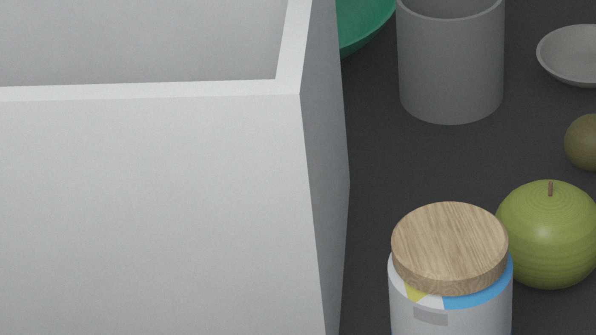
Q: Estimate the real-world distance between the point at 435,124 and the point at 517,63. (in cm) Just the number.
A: 10
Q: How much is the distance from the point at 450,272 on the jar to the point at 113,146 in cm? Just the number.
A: 17.8
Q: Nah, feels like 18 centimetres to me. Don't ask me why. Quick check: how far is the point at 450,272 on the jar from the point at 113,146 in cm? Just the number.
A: 17.8
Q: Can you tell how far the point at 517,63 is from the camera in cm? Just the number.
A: 95.2
